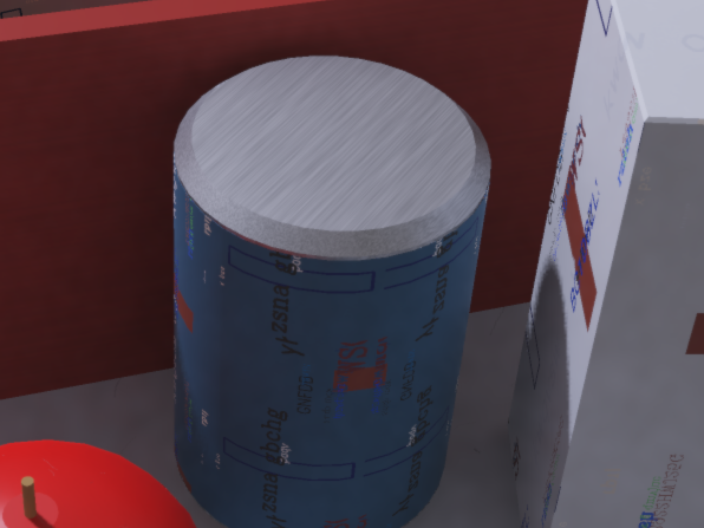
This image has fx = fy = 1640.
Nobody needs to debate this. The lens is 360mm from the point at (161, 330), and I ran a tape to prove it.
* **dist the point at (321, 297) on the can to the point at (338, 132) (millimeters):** 33
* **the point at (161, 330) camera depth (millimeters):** 360
